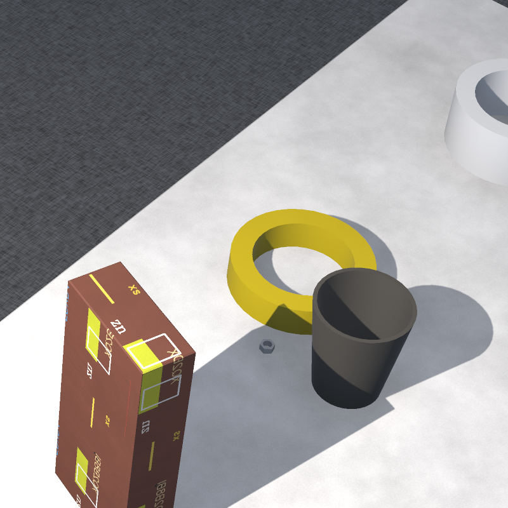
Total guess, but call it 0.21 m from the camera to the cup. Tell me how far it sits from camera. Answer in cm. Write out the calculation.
Real size ≈ 6.4 cm
Edge pixels: (311, 337), (406, 339)
Size in pixels = √((406 − 311)² + (339 − 337)²) = 95 px
Focal length ≈ 1730 px
Distance = focal length × real size / size in pixels = 1730 × 6.4 / 95 = 116.5 cm
